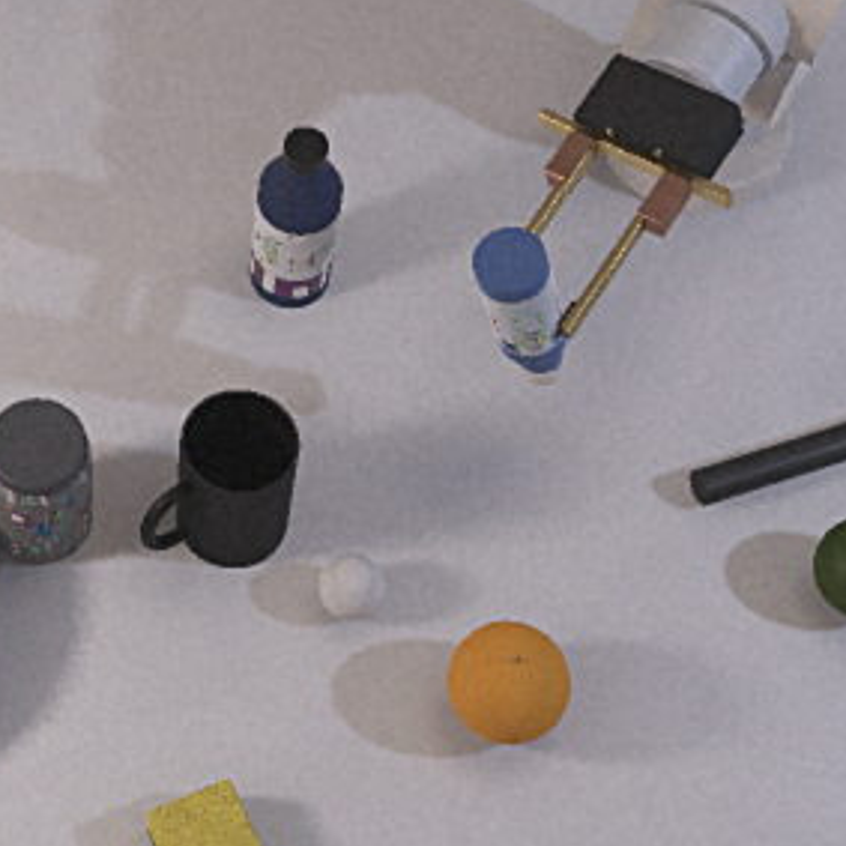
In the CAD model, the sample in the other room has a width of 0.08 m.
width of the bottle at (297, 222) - 0.05 m
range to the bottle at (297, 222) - 1.5 m
